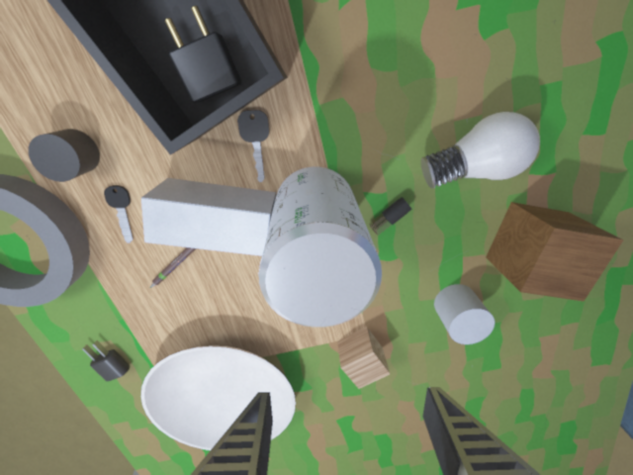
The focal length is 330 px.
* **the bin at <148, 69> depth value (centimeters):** 22.9
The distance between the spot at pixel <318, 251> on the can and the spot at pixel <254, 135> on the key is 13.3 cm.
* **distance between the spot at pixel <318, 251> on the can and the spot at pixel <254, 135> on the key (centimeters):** 13.3
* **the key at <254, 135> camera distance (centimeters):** 25.6
